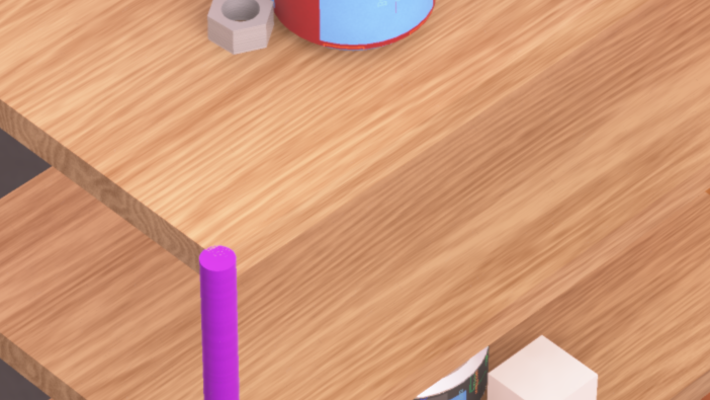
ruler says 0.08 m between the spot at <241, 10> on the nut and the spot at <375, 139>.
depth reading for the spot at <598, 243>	1.61 m
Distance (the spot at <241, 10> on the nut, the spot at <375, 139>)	0.08 m
